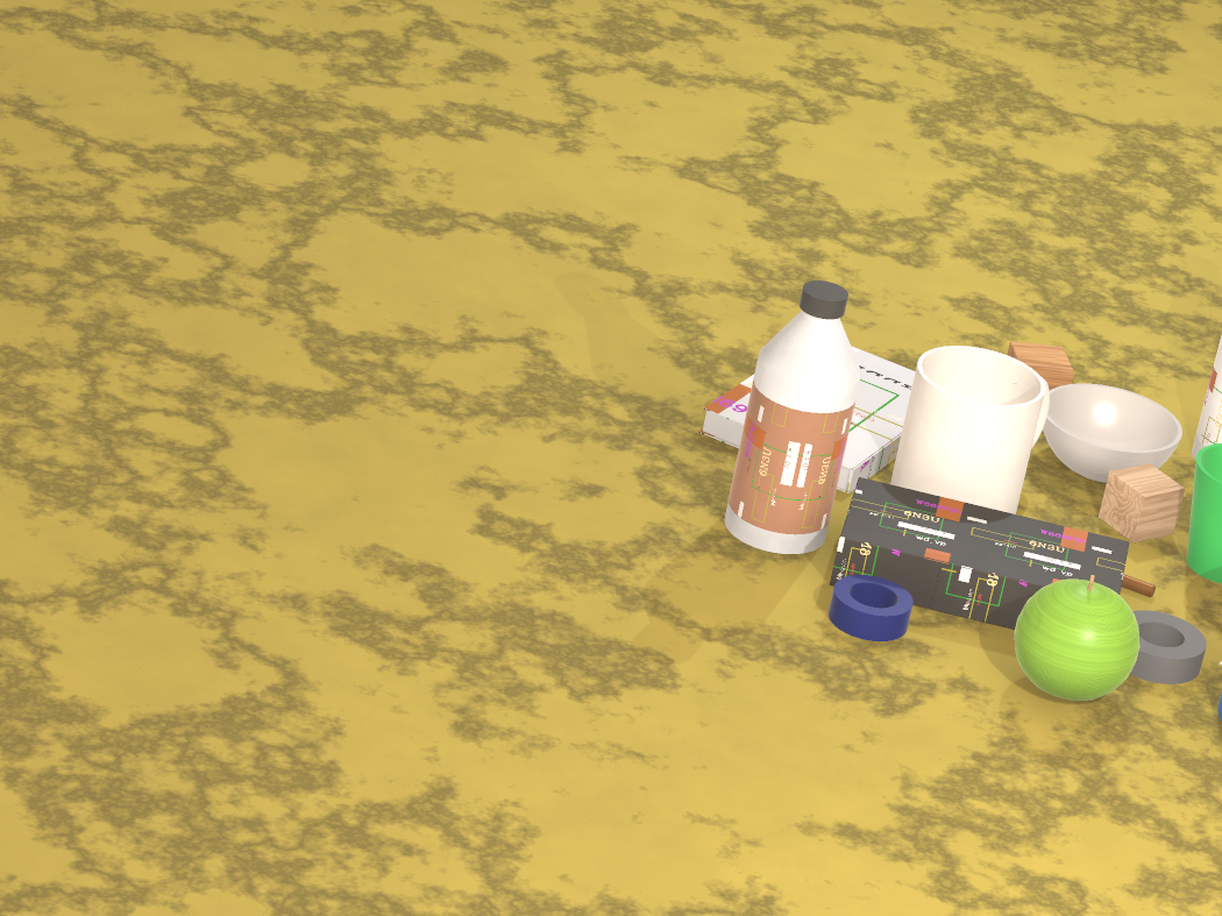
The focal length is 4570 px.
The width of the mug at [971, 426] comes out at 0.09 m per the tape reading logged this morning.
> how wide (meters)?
0.09 m
